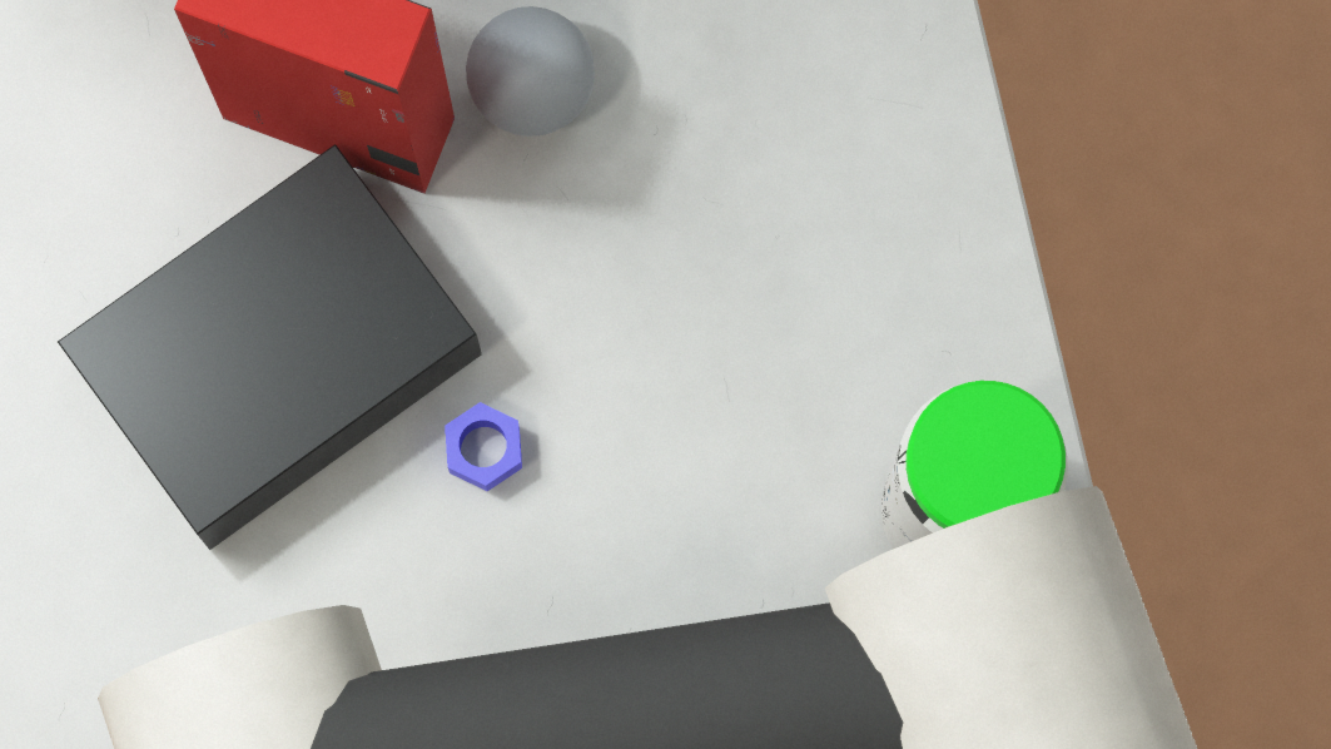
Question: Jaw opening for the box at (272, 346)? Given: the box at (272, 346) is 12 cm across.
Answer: 12 cm

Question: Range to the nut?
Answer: Approximately 134 cm

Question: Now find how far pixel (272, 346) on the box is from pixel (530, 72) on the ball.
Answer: Approximately 13 cm

